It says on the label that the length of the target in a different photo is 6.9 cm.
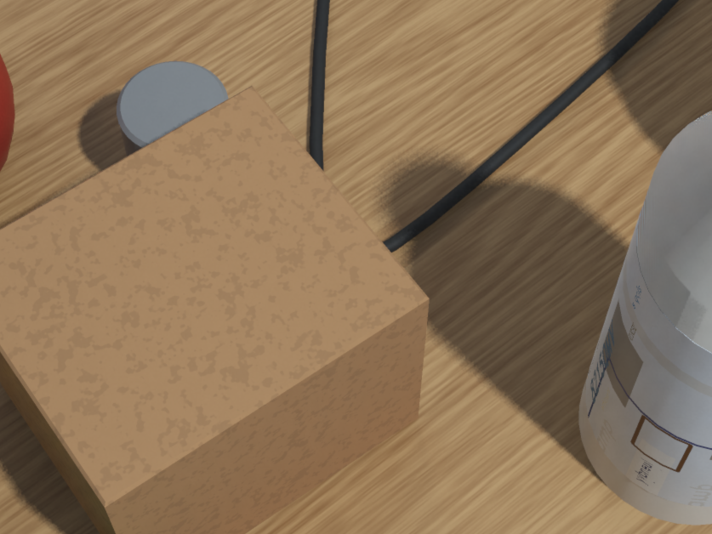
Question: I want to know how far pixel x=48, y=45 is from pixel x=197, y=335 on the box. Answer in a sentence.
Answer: A straight line from pixel x=197, y=335 on the box to pixel x=48, y=45 would be 17 cm long.

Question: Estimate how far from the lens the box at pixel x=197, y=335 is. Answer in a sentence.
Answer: Relative to the camera, the box at pixel x=197, y=335 sits at a depth of 35.4 cm.

